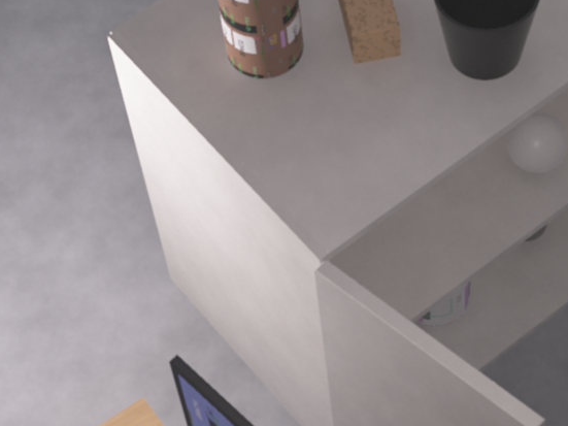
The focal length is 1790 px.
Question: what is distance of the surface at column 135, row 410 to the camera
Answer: 1.75 meters

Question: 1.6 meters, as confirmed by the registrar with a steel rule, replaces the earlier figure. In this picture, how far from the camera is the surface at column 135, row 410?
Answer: 1.6 meters

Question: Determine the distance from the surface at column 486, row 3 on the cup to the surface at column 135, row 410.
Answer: 0.49 meters

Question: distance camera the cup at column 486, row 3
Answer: 1.38 meters

